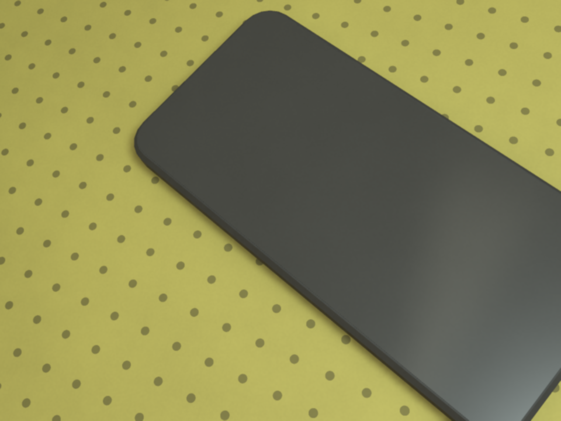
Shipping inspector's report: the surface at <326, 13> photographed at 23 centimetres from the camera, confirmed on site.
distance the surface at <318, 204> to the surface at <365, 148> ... 2.3 centimetres
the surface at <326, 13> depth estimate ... 23 centimetres
